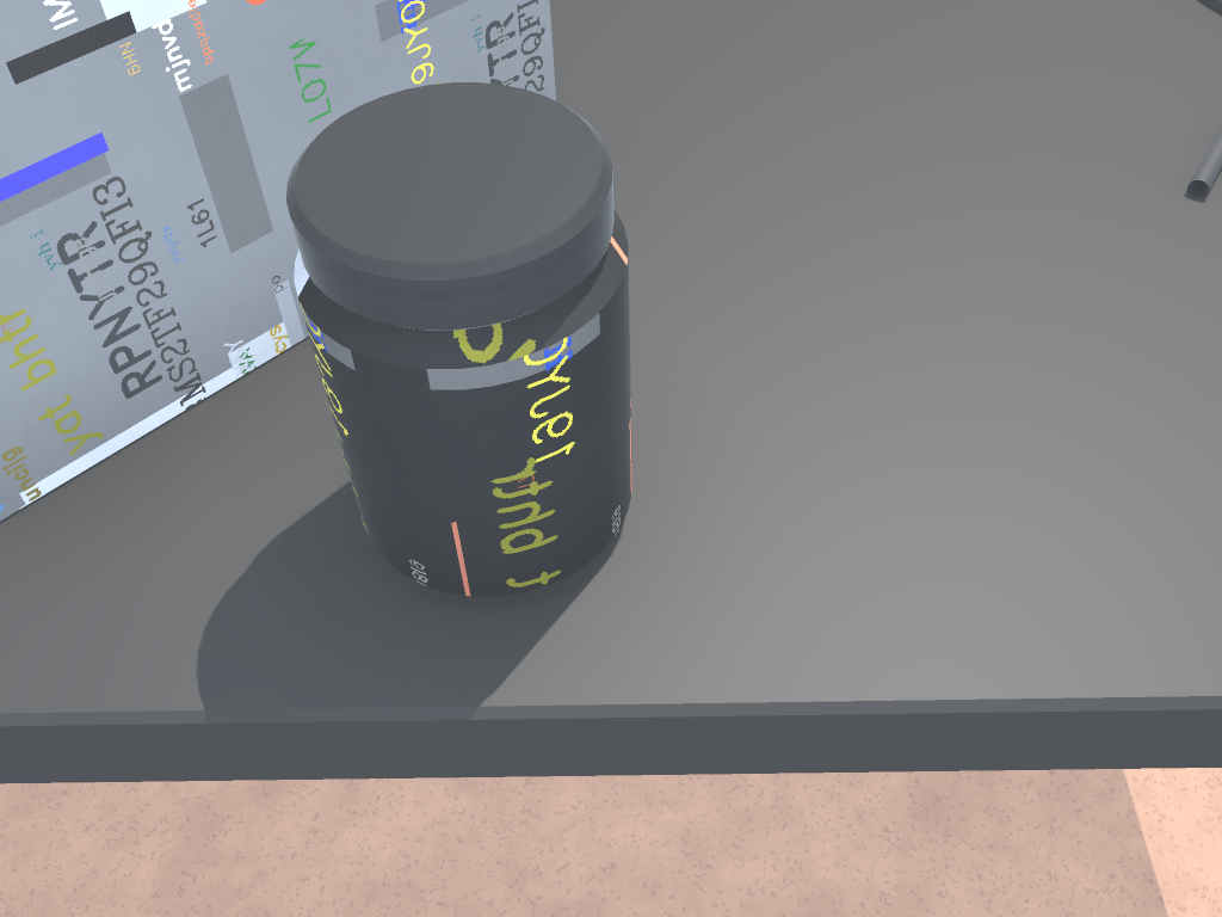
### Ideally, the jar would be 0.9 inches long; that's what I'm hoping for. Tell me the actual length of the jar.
approximately 4.2 inches

